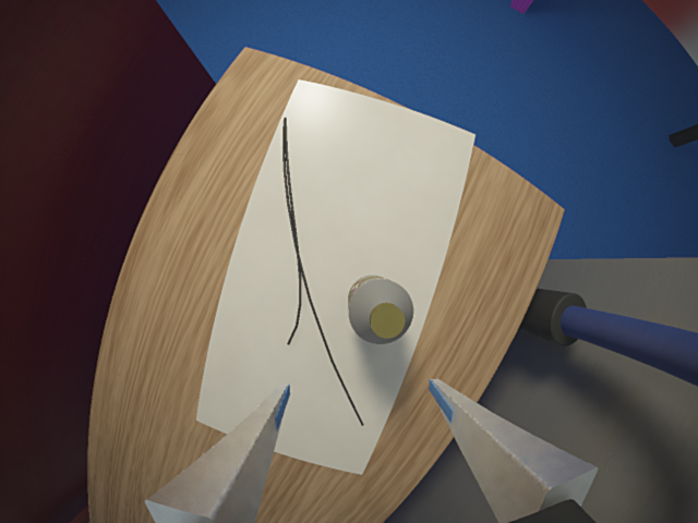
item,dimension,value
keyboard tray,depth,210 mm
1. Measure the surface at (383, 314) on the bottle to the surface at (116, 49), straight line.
About 609 mm.
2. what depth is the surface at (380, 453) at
About 406 mm.
